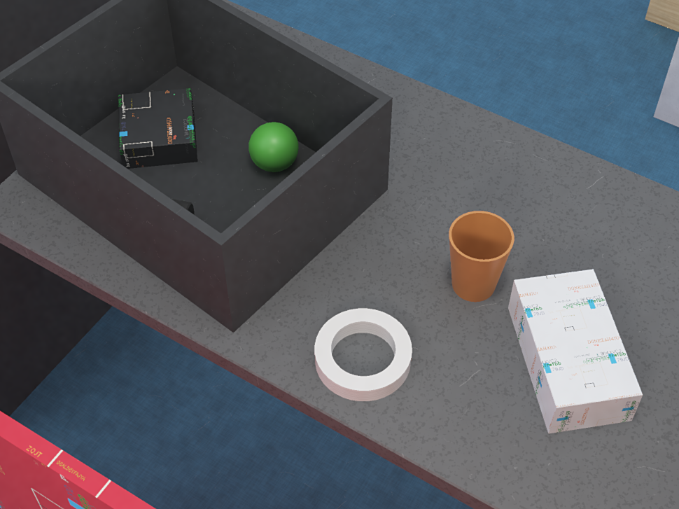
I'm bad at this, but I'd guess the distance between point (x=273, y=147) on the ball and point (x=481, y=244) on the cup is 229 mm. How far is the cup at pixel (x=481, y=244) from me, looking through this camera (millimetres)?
1324
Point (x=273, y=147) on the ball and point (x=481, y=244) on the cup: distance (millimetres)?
304
